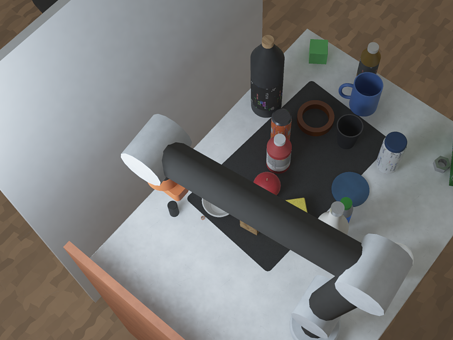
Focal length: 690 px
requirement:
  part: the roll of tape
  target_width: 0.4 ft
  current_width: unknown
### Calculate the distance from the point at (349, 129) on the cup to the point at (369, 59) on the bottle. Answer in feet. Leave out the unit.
0.7

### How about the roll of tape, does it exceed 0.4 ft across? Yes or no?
No

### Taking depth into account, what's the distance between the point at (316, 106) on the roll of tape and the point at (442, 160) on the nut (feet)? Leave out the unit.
1.2

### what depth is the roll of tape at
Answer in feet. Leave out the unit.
6.4

